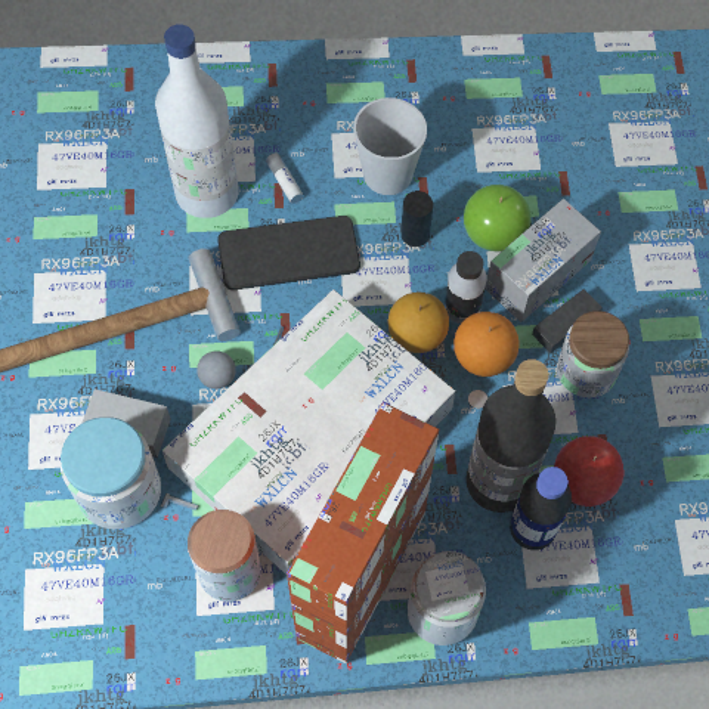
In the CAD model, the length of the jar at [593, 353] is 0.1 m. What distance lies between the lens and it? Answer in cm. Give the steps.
True size ≈ 10.0 cm, as given
Endpoints: (578, 395), (608, 313)
Size in pixels = sqrt((608 - 578)^2 + (395 - 313)^2) = 87 px
Focal length ≈ 1370 px
Depth = focal length * true size / size in pixels = 1370 * 10.0 / 87 = 157.5 cm
